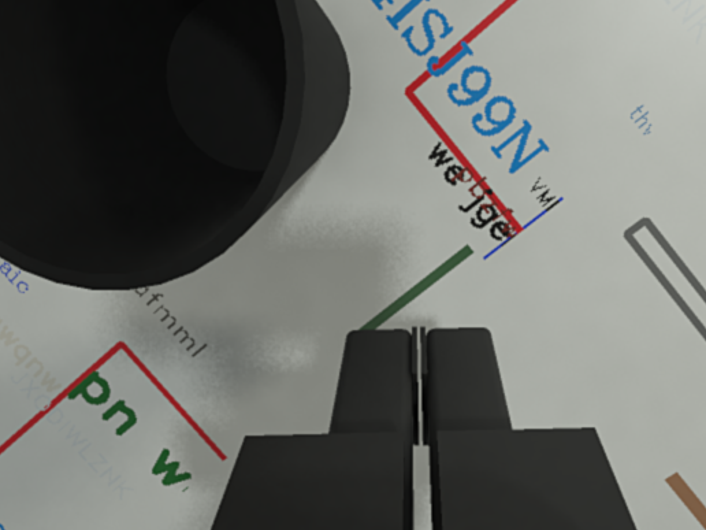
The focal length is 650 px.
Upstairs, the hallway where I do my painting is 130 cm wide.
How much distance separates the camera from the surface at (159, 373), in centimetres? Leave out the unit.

21.3

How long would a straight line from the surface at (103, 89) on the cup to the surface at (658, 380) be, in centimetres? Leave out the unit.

16.4

